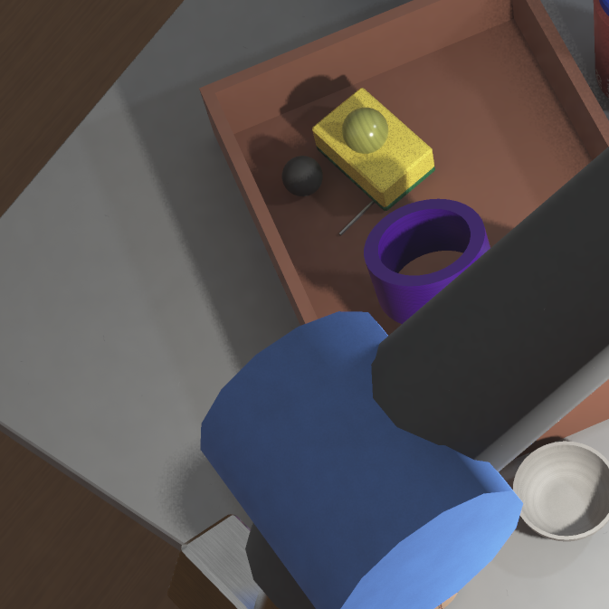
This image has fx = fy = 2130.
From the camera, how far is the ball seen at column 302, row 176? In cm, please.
It's about 183.5 centimetres away.
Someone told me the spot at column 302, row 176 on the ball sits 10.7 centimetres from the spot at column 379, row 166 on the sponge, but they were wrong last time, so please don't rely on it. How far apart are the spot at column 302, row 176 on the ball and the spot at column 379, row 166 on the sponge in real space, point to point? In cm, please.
It's about 6.7 centimetres.
